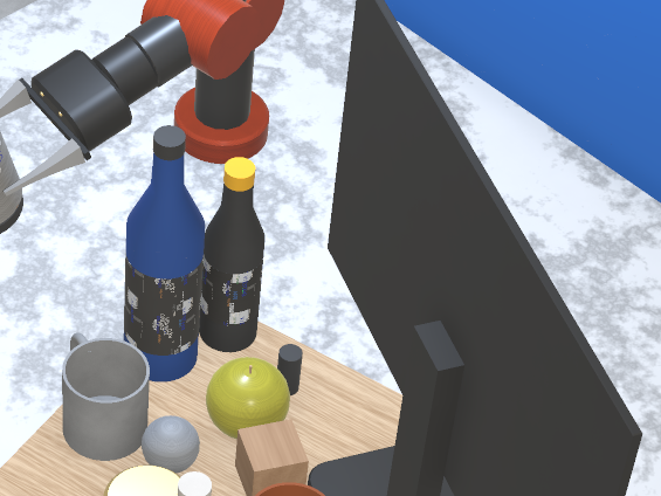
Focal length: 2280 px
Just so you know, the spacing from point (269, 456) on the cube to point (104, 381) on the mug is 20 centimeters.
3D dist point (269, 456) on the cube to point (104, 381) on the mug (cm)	20
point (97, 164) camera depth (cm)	252
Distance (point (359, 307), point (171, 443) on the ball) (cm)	23
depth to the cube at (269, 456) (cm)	217
